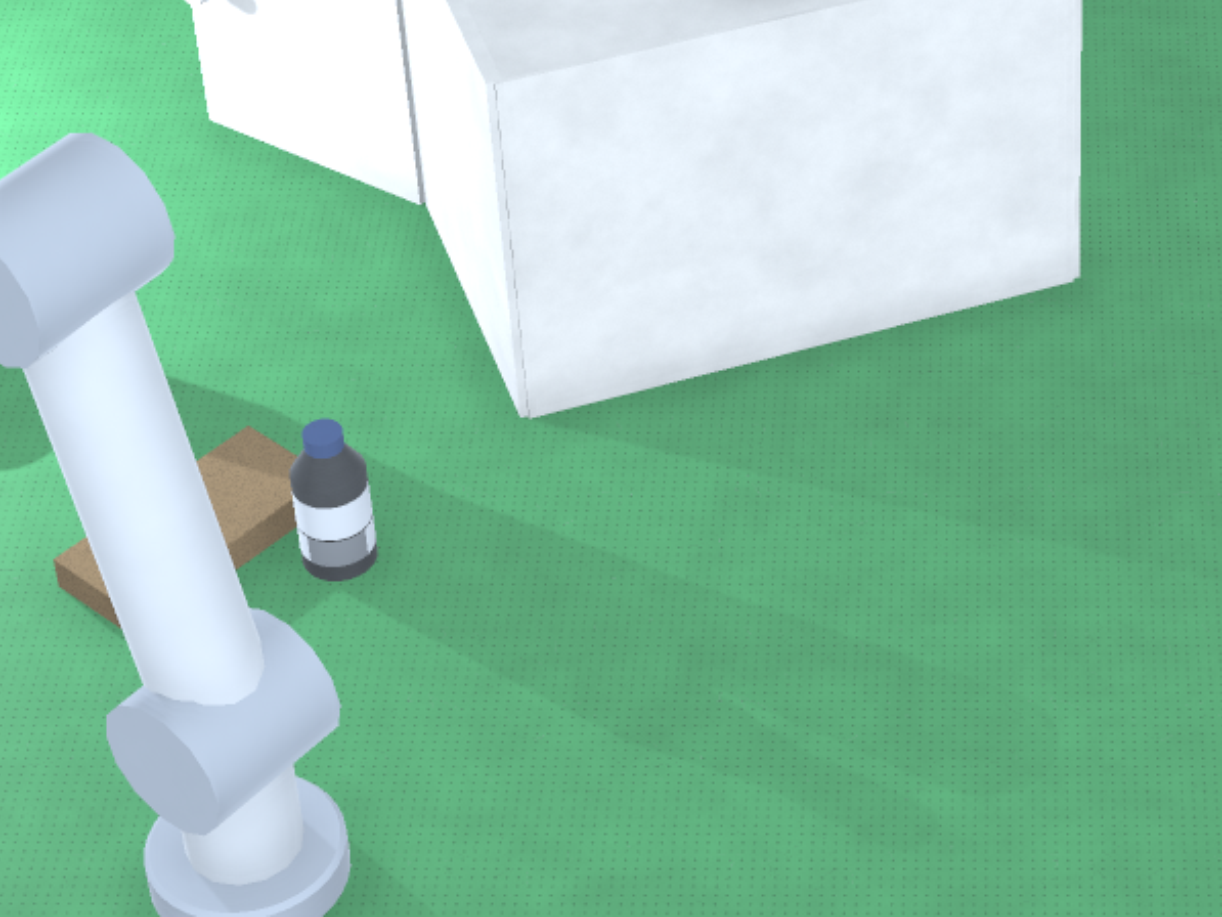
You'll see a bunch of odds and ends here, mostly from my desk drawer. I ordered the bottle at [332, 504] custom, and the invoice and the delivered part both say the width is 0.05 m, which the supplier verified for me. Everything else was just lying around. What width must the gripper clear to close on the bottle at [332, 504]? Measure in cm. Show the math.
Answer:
Actual size = 5.0 cm (your figure)
So the width is 5.0 cm.
